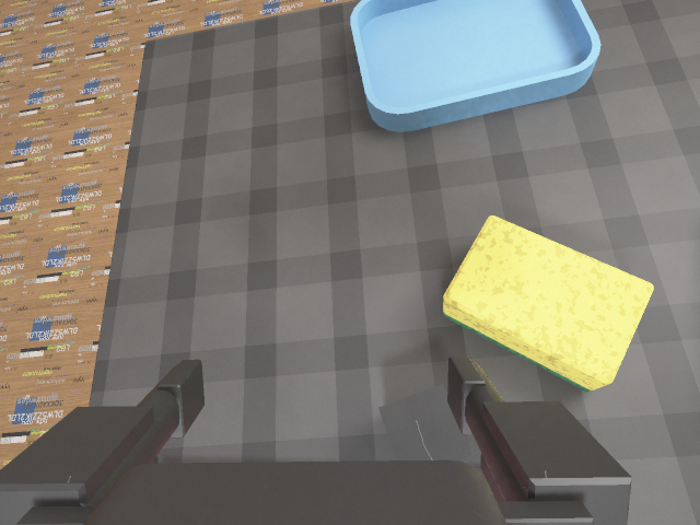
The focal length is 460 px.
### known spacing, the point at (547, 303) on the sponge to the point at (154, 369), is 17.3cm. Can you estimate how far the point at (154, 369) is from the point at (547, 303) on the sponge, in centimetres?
I get 17.3 cm.

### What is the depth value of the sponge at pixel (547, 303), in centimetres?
It's 17.1 cm away.

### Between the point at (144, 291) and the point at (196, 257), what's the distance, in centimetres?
I get 3 cm.

